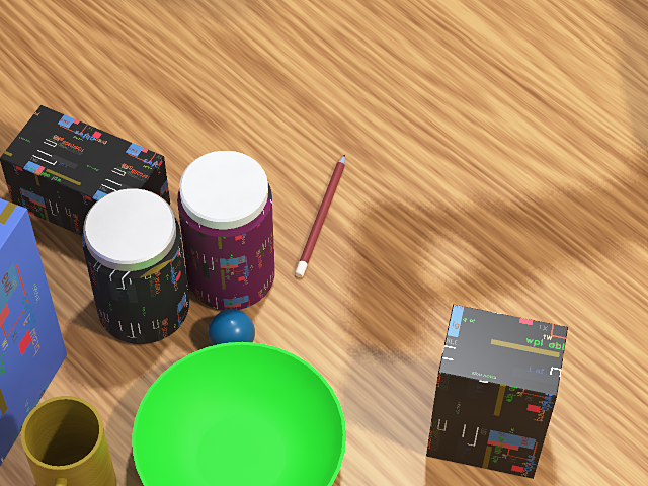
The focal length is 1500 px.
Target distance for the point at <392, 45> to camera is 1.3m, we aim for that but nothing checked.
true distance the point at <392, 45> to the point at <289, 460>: 0.5m
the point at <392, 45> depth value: 1.6m
